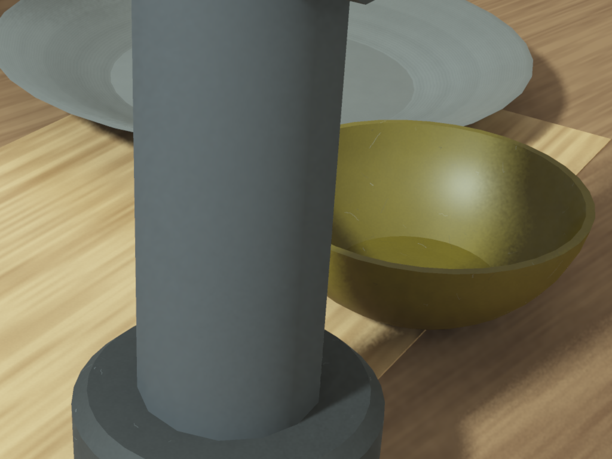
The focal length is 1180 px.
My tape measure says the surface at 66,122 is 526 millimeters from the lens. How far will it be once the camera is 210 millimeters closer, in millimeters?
Going by the figure you gave, it's 316 millimeters.

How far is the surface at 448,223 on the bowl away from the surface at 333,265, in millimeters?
Straight line: 94 millimeters.

